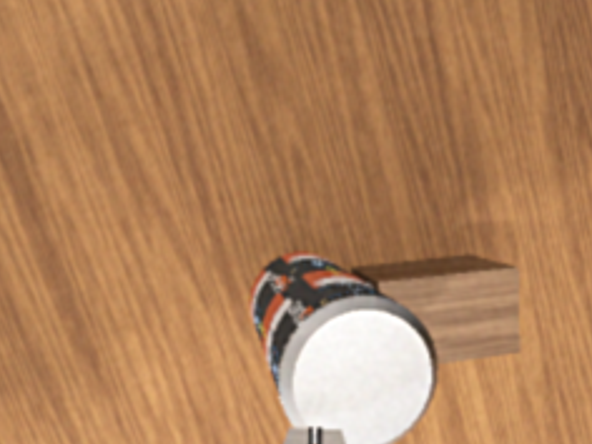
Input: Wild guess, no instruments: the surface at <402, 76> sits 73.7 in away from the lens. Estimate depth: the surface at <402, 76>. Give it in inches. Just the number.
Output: 12.3
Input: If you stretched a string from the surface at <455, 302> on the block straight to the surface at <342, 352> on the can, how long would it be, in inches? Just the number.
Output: 4.3
